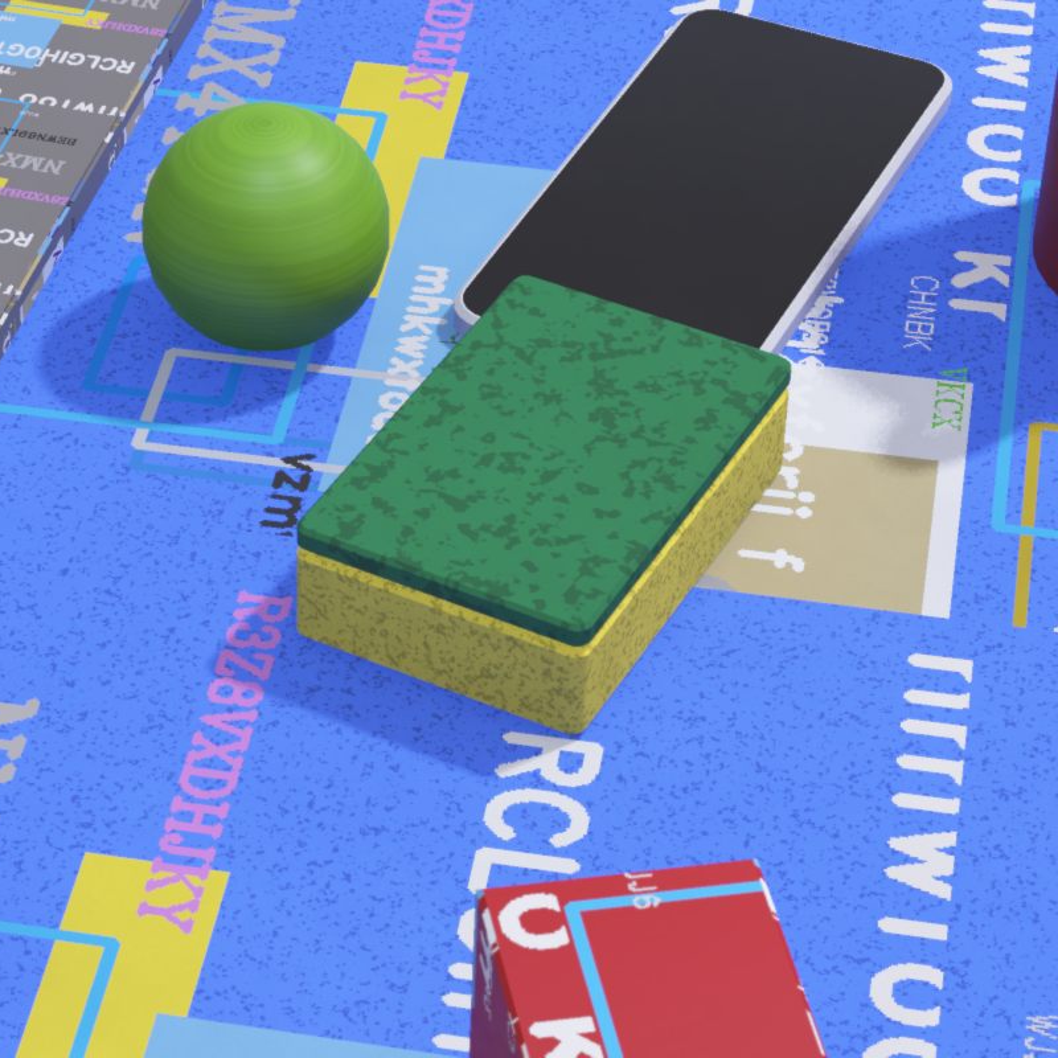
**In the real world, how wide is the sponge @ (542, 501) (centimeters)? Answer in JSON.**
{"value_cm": 7.2}

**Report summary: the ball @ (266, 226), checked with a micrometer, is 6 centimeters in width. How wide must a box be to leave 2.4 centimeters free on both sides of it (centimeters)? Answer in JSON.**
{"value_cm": 10.8}

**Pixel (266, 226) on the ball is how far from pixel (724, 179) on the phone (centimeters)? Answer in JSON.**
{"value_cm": 14.6}

